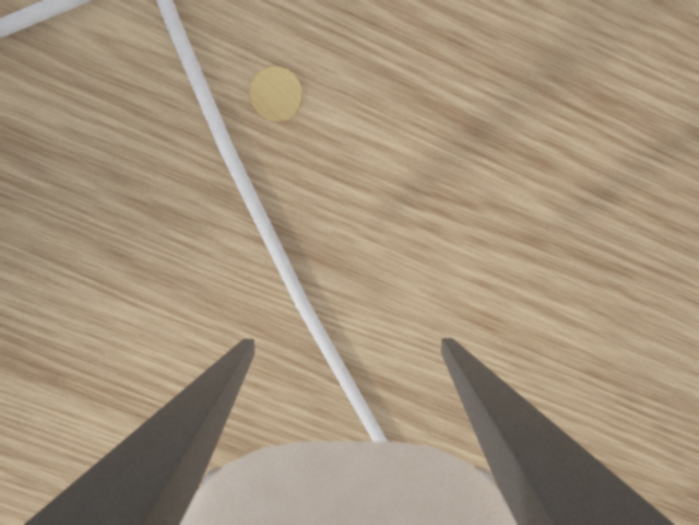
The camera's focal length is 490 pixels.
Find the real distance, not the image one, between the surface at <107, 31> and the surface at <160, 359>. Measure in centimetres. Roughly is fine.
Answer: 13
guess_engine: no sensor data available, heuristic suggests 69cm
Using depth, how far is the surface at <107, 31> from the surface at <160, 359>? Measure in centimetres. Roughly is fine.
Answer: 13
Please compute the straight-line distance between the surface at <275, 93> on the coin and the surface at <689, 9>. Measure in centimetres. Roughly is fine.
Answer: 16
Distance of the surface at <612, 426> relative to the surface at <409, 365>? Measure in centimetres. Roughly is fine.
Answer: 10
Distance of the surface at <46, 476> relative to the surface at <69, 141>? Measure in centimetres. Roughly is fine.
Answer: 15
